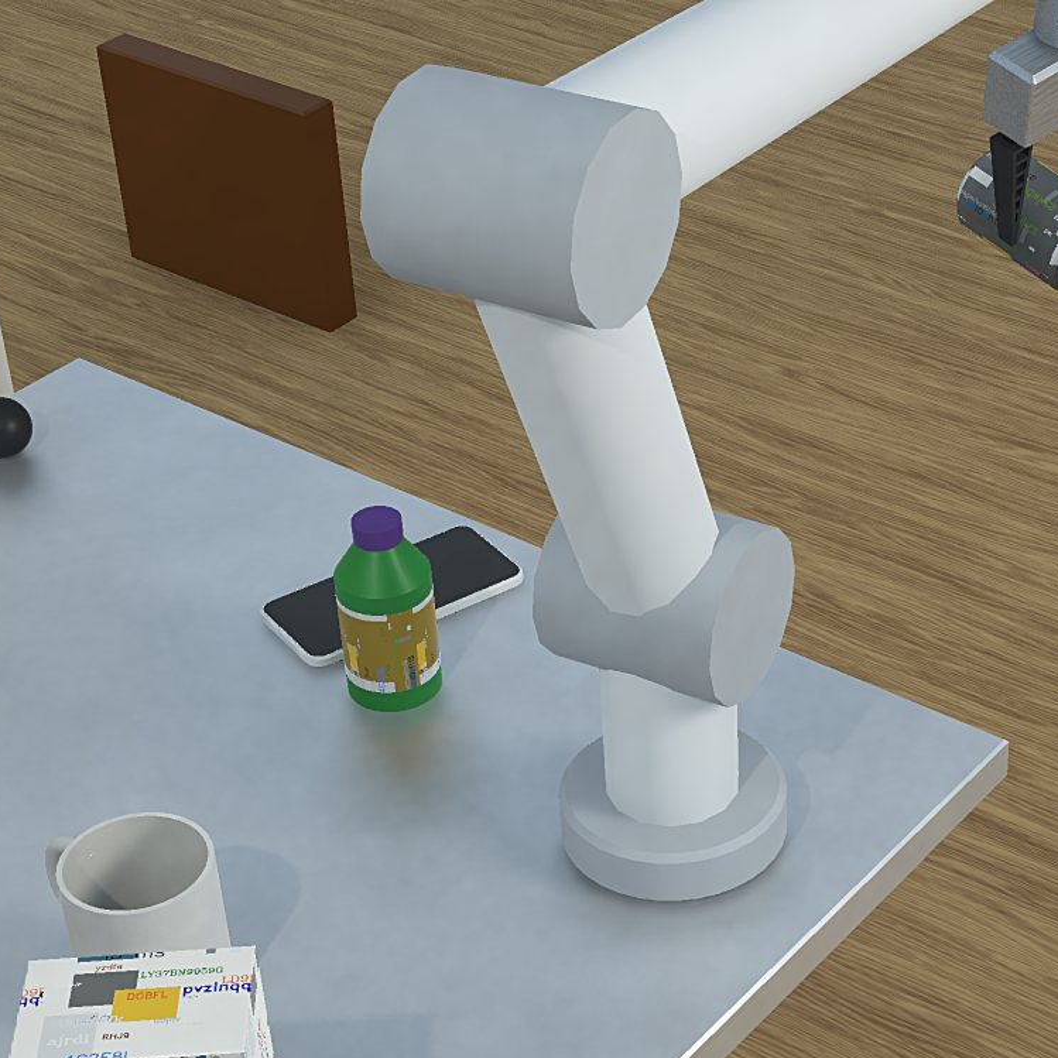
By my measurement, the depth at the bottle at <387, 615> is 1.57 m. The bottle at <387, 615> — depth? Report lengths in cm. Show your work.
Distance from the camera = 157.0 cm (from the question)
So the depth is 157.0 cm.
